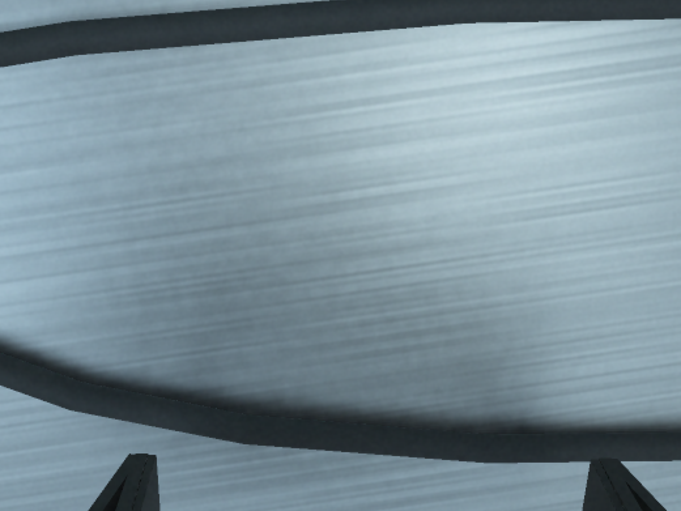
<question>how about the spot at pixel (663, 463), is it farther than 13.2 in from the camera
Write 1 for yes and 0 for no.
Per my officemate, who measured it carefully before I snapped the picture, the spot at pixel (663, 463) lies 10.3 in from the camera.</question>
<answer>0</answer>
